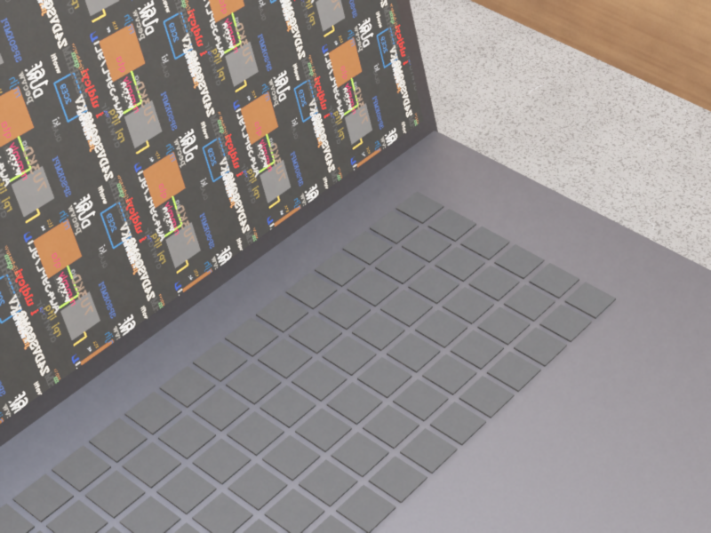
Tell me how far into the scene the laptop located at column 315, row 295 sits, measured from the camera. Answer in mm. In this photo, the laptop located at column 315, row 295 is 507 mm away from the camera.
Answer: 507 mm
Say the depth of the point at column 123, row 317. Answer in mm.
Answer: 481 mm
